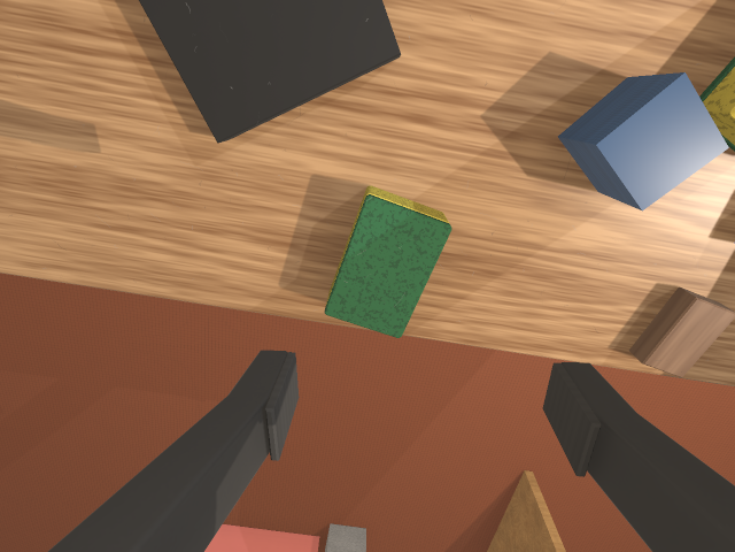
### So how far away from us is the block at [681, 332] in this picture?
Around 11.3 in

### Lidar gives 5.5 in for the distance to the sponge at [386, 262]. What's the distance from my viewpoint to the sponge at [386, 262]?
5.5 in

